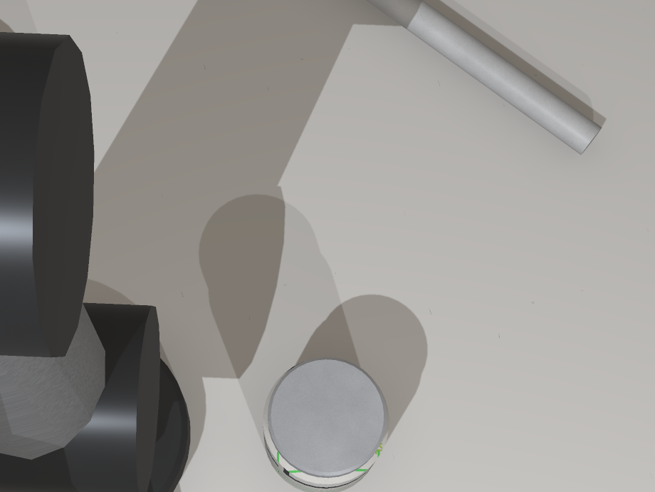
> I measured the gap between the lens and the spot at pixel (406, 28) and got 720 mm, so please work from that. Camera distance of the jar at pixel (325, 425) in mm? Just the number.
582
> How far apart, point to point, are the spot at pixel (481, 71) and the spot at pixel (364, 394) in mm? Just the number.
222
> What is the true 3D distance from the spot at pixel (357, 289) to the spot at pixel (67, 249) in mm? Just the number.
370
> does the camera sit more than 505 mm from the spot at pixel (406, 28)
Yes
